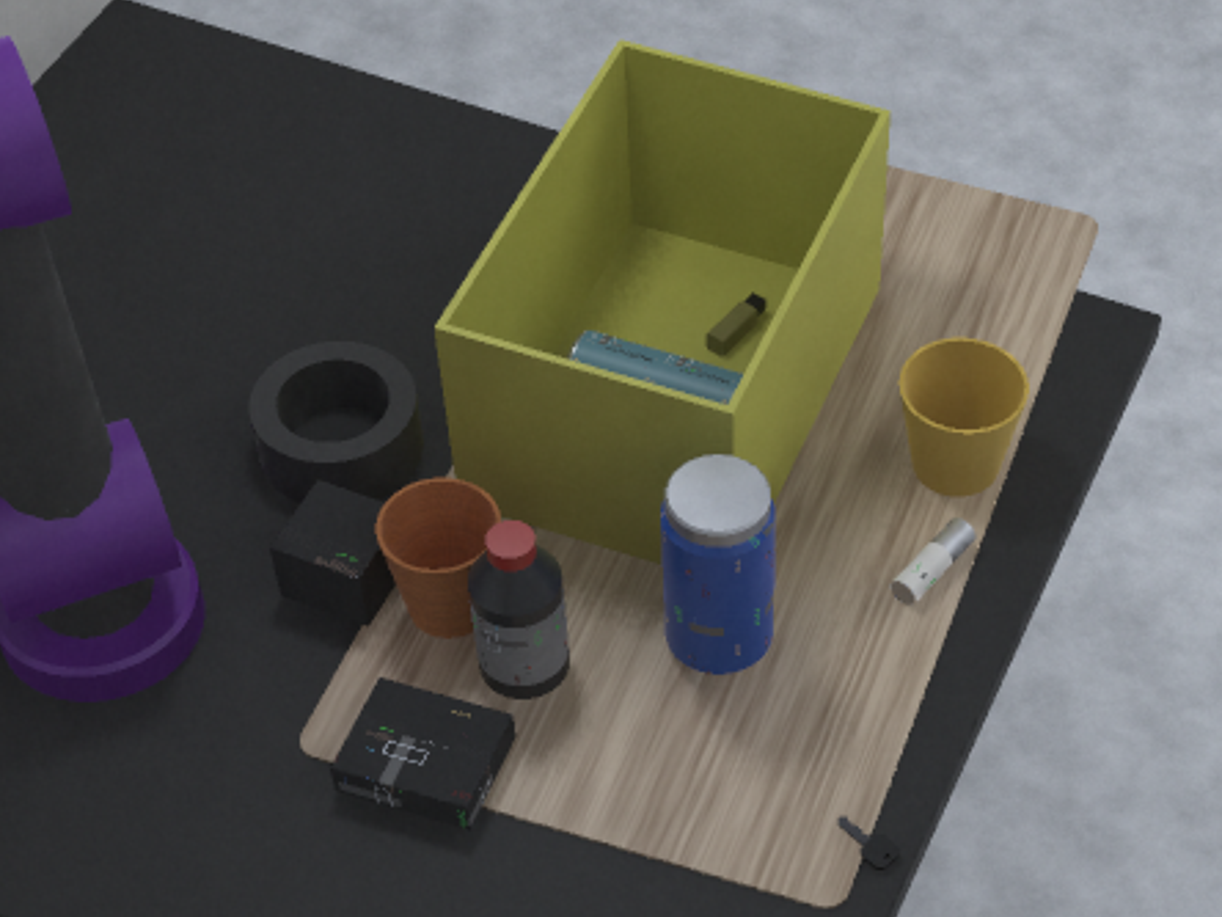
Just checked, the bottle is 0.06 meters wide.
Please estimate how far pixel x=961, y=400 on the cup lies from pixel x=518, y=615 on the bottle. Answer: 0.39 meters
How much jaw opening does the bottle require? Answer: 0.06 meters
